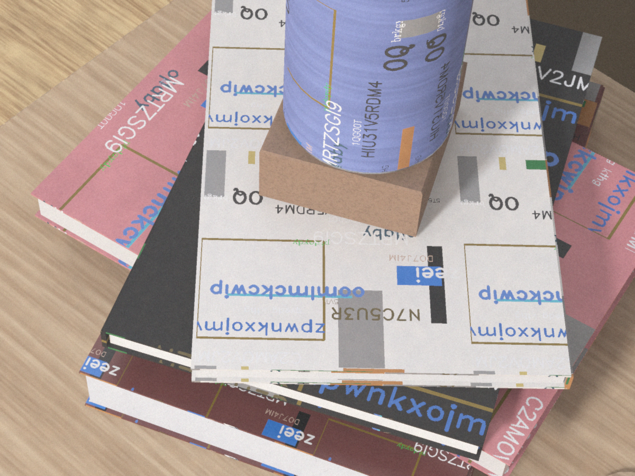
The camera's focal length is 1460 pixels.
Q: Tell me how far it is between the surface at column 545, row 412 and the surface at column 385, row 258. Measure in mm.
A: 86 mm
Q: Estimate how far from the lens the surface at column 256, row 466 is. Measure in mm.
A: 578 mm
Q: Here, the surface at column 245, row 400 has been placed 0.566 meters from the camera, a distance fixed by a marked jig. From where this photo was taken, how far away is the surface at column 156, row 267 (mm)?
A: 568 mm
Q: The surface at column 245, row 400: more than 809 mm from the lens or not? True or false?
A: false
